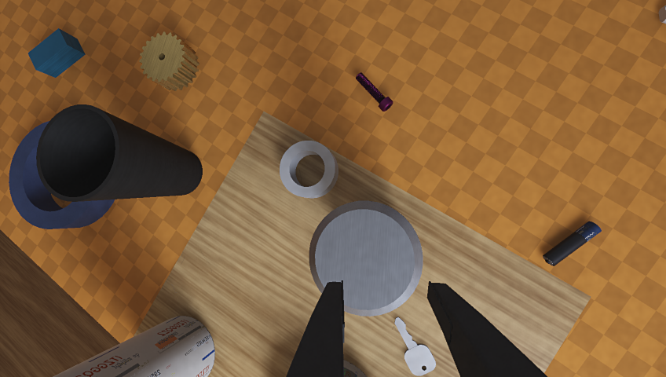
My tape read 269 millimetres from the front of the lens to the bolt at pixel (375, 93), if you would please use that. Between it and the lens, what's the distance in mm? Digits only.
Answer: 269
